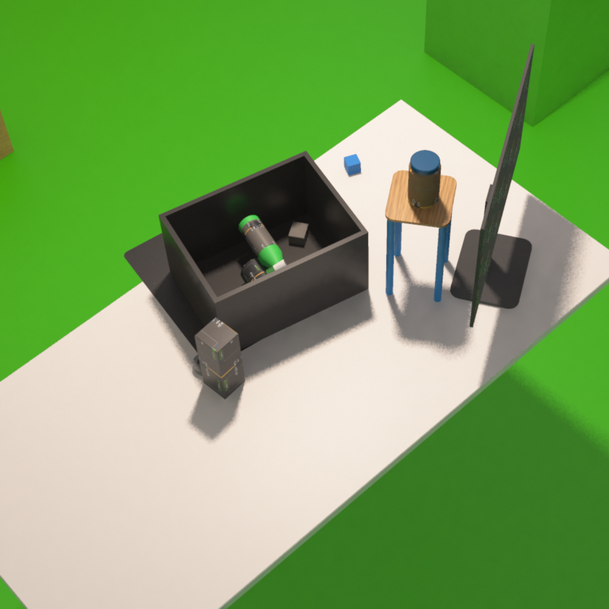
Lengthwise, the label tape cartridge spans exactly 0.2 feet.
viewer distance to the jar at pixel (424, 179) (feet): 9.2
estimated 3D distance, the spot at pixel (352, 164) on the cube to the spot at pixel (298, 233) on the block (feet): 0.9
